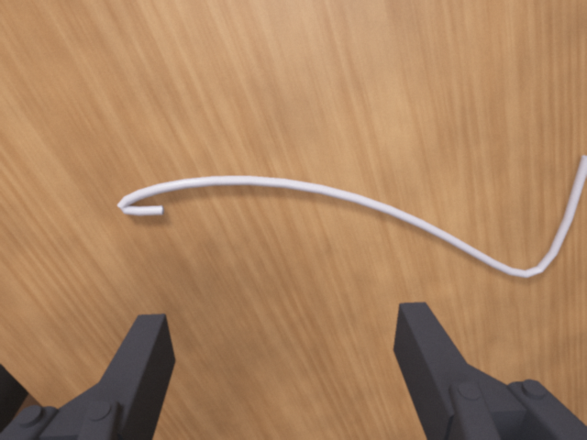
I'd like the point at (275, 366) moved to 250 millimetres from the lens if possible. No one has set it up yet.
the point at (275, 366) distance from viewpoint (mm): 270
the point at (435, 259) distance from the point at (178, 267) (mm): 160
